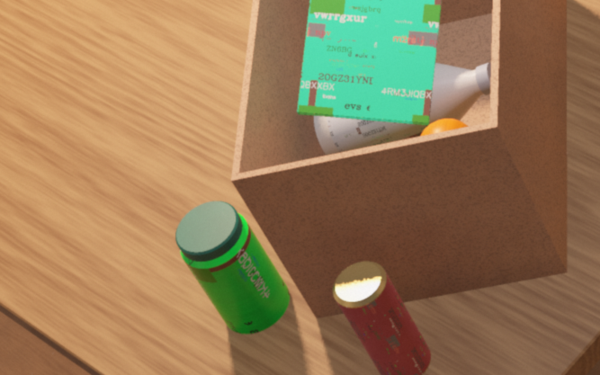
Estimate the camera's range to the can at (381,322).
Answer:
Roughly 2.18m
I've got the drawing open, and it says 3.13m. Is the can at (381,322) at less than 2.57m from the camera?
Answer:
No
